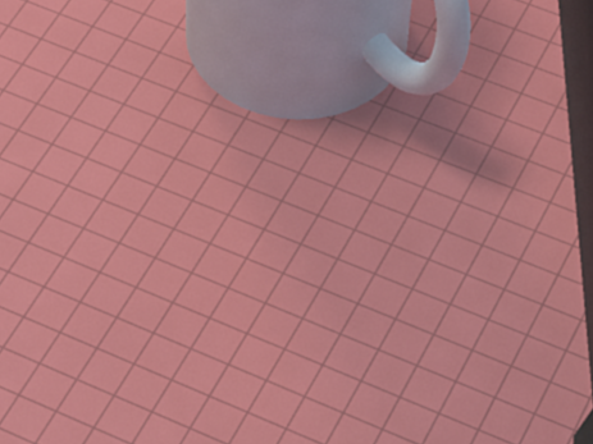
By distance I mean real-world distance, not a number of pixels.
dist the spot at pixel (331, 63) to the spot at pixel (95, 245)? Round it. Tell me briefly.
Somewhere around 9 centimetres.
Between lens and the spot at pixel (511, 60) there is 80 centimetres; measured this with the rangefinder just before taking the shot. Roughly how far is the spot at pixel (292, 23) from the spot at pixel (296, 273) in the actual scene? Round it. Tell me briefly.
8 centimetres
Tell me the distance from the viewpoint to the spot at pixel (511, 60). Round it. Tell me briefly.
80 centimetres.
